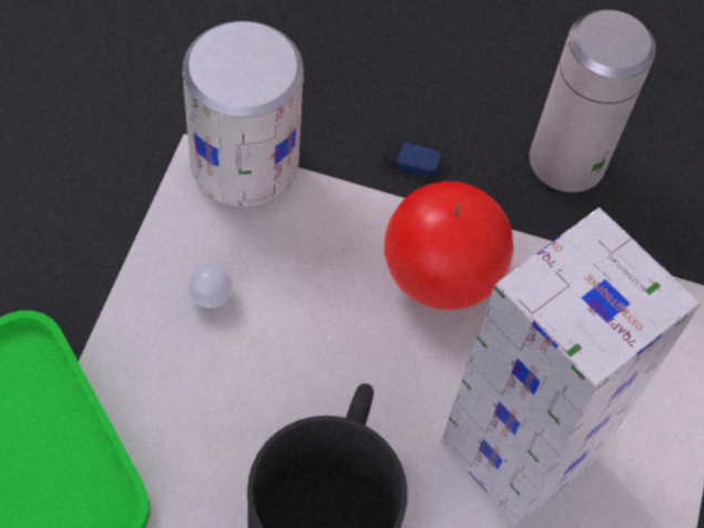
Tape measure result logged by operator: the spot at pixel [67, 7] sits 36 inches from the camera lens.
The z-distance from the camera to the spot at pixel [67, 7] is 36 inches.
